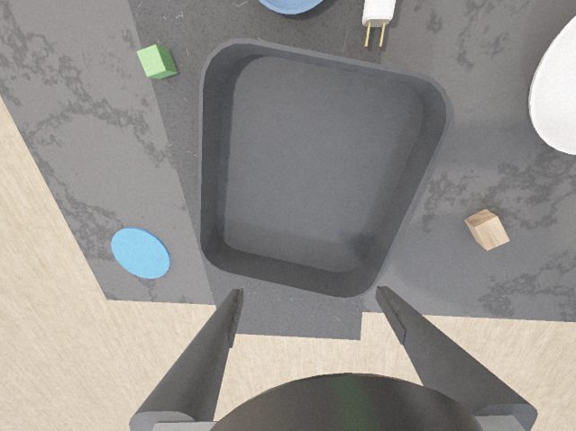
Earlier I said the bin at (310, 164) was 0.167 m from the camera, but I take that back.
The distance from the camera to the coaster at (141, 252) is 0.375 m.
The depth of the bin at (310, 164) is 0.281 m.
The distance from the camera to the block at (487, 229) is 0.274 m.
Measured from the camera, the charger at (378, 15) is 0.197 m away.
